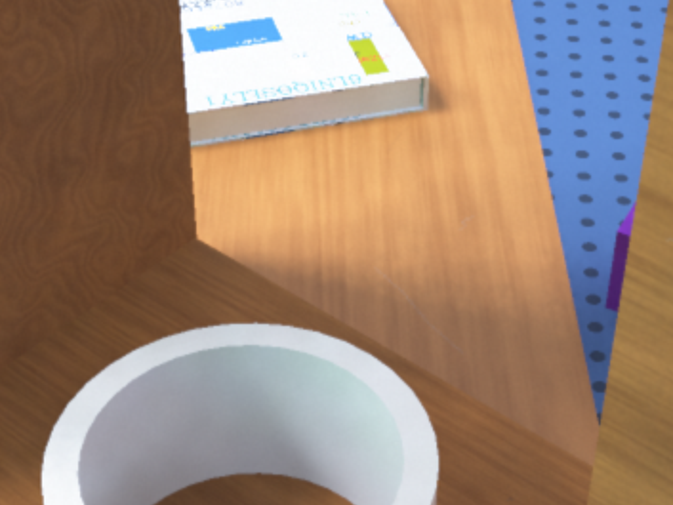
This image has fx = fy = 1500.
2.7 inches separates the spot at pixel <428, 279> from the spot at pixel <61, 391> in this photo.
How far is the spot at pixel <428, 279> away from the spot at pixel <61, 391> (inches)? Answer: 2.7
